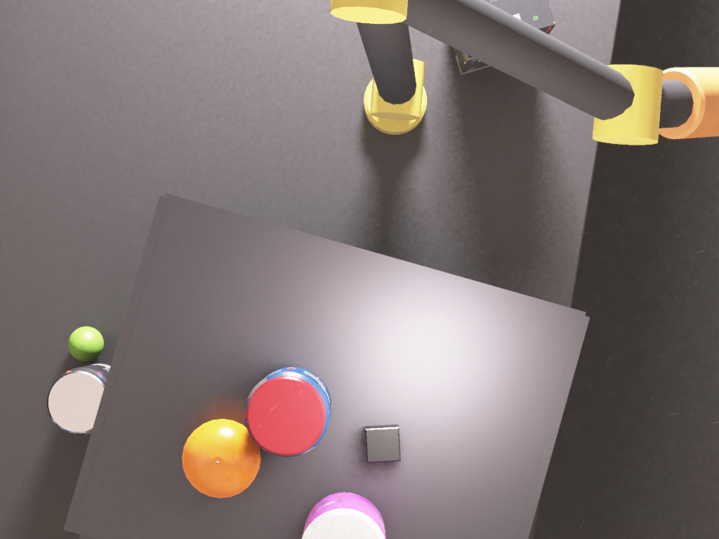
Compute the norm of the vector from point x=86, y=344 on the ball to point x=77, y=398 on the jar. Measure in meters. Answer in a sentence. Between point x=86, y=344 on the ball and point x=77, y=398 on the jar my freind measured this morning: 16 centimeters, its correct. It's 0.16 m, as stated.
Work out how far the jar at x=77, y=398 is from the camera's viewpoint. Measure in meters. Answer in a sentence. The camera is 2.1 m from the jar at x=77, y=398.
